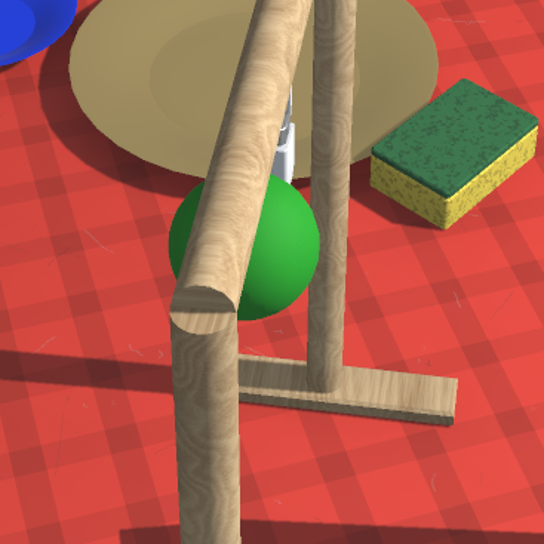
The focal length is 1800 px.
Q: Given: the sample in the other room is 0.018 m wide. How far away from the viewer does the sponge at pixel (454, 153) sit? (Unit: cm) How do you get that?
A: True span ~ 7.5 cm
Edge pixels: (420, 111), (488, 193)
Apparent span = sqrt((488 - 420)**2 + (193 - 111)**2) = 107 px
Distance from the camera = focal length * true span / apparent span = 1800 * 7.5 / 107 = 126.2 cm
